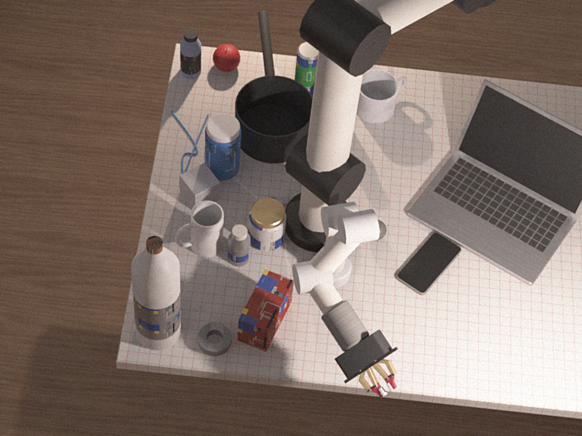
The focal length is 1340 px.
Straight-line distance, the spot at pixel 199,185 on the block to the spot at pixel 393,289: 0.45 m.
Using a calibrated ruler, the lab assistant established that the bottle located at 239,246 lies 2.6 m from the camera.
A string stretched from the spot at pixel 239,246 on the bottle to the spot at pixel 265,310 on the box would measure 0.16 m.
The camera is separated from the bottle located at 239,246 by 2.6 m.
